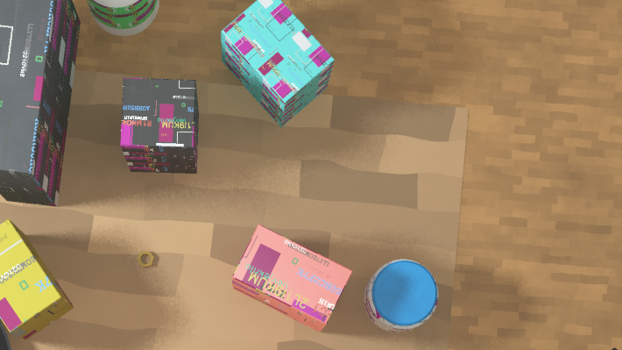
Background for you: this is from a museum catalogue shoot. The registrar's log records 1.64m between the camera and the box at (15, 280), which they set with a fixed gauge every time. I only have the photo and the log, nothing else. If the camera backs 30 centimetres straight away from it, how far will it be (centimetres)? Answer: Going by the figure you gave, it's 194 centimetres.
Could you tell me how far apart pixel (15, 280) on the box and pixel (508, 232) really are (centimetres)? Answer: It comes to 44 centimetres.
